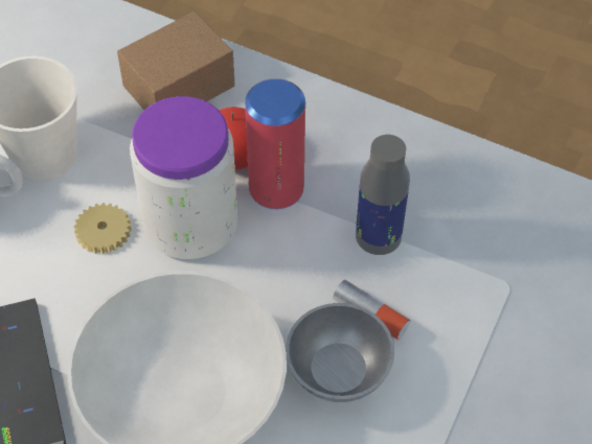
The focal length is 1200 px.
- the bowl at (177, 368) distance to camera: 104 centimeters
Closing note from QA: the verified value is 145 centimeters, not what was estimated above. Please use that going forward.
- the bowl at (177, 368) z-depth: 145 centimeters
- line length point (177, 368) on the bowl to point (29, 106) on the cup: 43 centimeters
